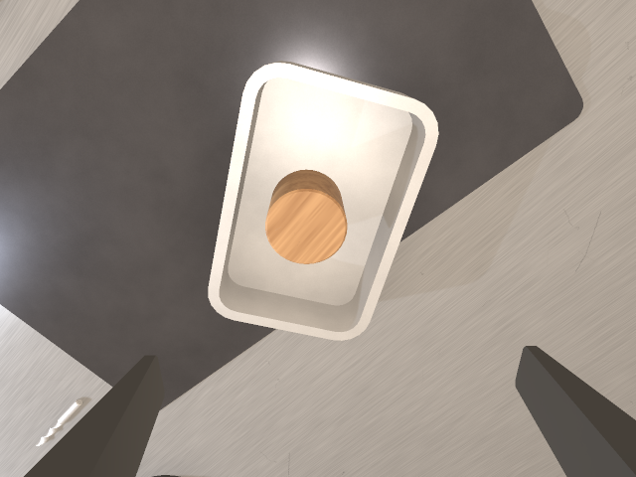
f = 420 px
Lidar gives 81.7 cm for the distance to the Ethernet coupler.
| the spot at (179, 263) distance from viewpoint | 31.5 cm |
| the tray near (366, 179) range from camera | 28.8 cm |
